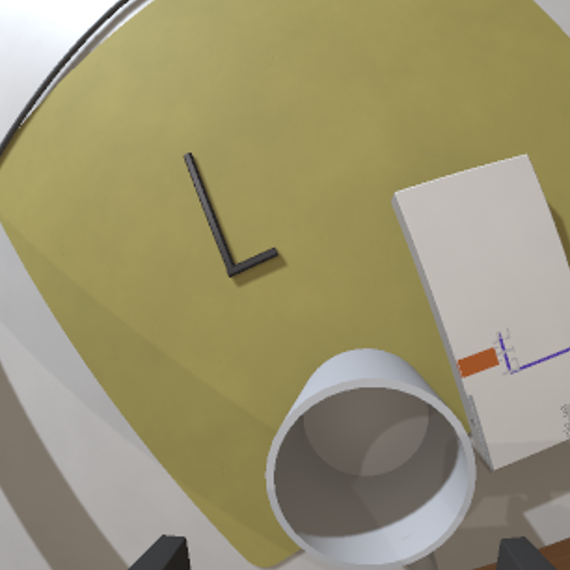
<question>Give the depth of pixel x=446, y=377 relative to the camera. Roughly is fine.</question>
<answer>The depth is 0.23 m.</answer>
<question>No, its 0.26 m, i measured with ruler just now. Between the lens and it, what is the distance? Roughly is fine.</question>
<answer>Depth: 0.26 m.</answer>
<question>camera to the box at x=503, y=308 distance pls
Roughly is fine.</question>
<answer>Depth: 0.23 m.</answer>
